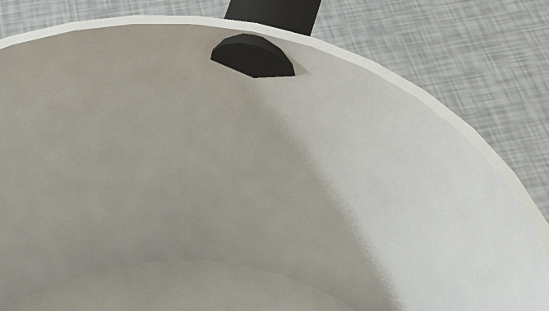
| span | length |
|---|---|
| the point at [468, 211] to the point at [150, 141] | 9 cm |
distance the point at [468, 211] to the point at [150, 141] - 9 cm
